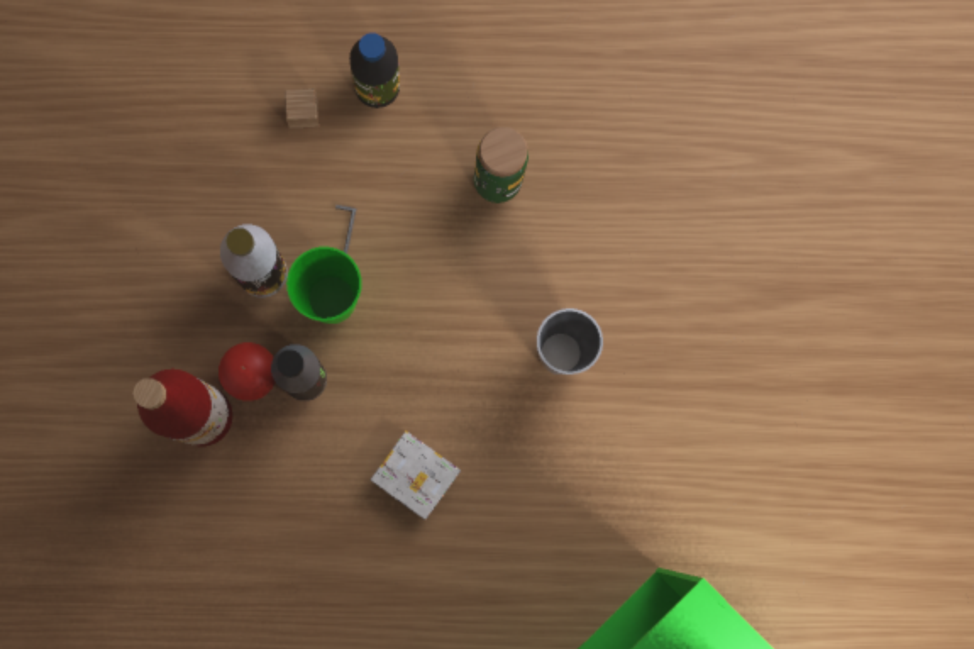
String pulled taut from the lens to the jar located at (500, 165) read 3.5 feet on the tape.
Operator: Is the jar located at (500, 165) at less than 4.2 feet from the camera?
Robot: Yes
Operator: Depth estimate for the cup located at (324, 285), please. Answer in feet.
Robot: 3.8 feet
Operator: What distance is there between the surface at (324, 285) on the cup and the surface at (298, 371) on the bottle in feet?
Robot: 0.5 feet
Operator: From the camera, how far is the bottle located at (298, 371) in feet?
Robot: 3.4 feet
